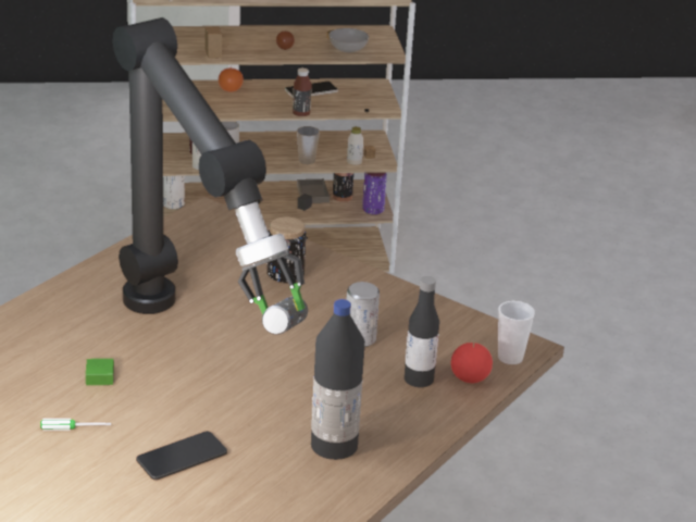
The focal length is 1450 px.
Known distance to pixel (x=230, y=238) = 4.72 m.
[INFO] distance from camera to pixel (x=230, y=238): 4.72 m
